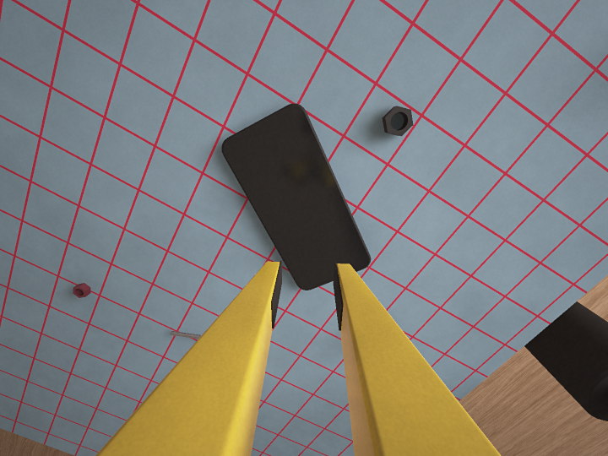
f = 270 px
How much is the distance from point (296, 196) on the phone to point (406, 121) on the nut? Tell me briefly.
Estimated: 10 centimetres.
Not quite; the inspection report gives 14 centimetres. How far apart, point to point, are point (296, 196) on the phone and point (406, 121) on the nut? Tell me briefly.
From what you told me, 14 centimetres.
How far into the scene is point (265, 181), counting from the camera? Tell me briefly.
It's 31 centimetres away.
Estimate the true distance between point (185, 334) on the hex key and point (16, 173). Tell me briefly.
I get 29 centimetres.
